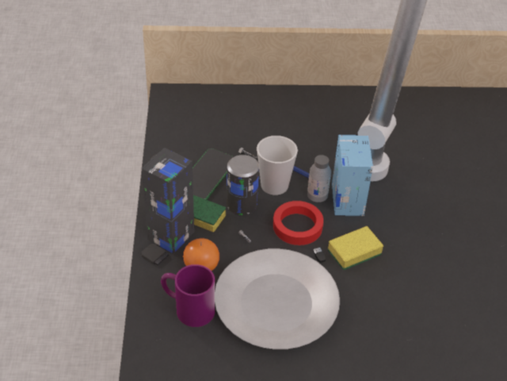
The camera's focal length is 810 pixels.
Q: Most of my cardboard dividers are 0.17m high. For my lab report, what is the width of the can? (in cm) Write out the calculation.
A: Depth: about 169.8 cm
Endpoints: (227, 184), (257, 185)
Size in pixels = sqrt((257 - 227)^2 + (185 - 184)^2) = 30 px
Physical size = depth * size in pixels / focal length = 169.8 * 30 / 810 = 6.3 cm
